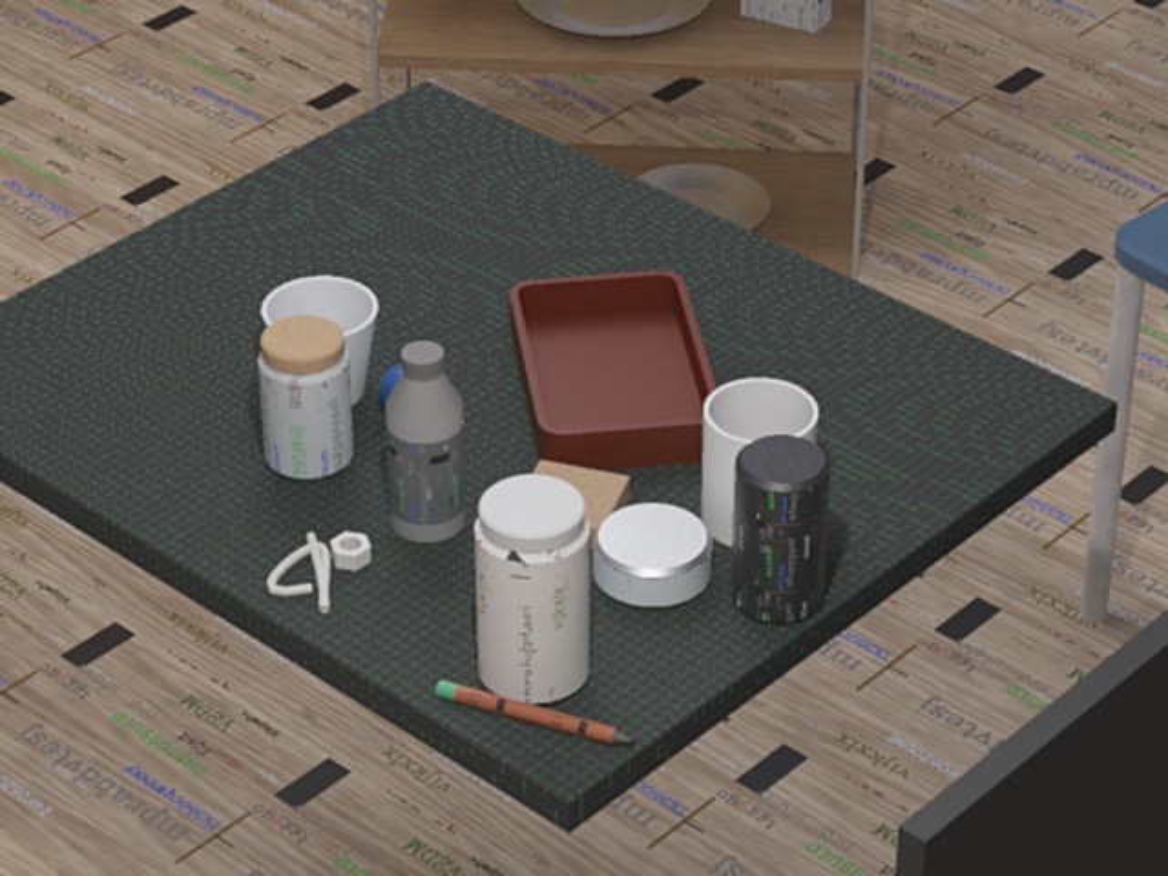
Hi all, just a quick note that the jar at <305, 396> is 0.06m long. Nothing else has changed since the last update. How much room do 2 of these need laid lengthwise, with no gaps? 0.12m
